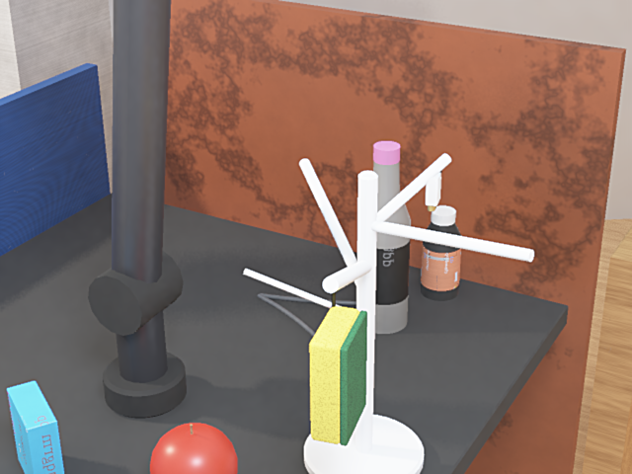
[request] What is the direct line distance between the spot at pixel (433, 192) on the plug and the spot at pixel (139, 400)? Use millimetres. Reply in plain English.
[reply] roughly 390 mm
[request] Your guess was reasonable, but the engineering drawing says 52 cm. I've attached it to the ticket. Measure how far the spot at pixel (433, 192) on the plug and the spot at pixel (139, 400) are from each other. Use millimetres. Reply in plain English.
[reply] No need to estimate: it's 520 mm.
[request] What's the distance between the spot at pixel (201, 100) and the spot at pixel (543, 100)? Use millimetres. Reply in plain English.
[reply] I get 706 mm.
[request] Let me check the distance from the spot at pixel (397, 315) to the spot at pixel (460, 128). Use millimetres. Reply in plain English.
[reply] I get 376 mm.
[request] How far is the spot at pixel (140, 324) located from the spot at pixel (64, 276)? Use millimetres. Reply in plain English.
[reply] It comes to 504 mm.
